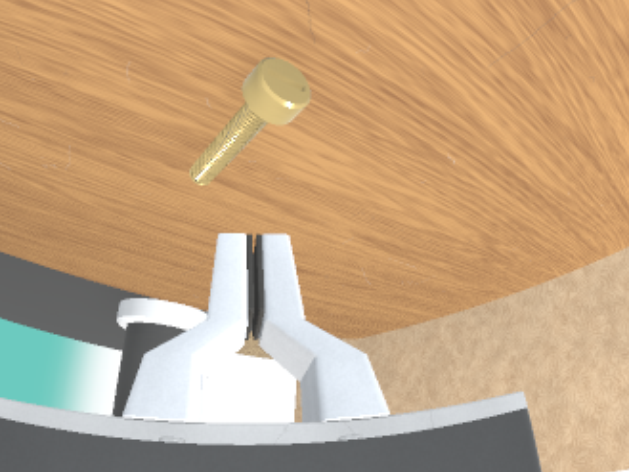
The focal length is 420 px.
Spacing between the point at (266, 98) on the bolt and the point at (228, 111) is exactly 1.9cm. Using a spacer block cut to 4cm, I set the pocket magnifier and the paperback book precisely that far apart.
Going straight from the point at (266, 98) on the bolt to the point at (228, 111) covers 1.9cm.
